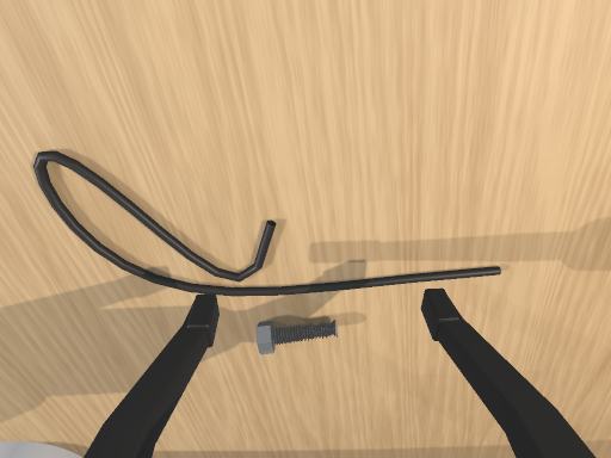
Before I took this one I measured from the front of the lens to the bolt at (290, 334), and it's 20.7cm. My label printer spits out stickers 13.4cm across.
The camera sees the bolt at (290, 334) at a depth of 20.7cm.
